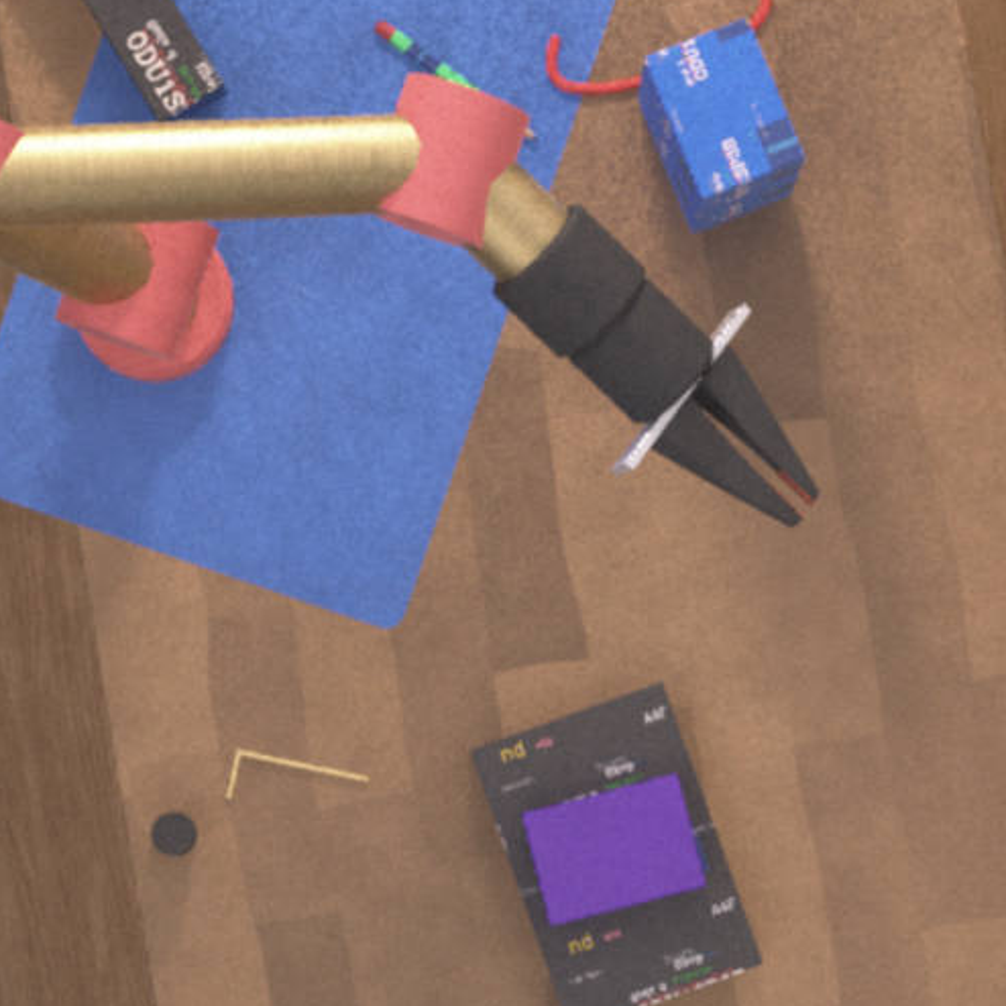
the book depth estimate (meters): 3.27
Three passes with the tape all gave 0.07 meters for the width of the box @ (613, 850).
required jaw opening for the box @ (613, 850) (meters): 0.07
